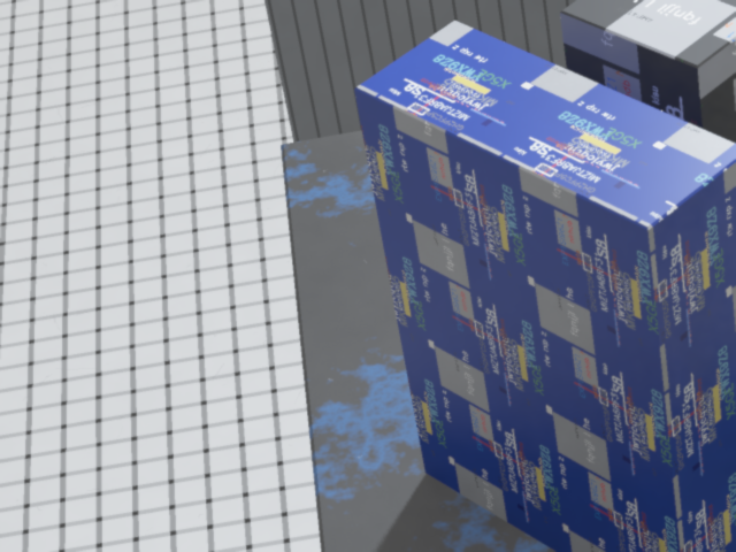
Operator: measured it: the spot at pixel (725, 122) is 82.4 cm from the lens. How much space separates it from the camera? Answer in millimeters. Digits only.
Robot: 824
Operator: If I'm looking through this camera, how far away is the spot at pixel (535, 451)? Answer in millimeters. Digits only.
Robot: 854
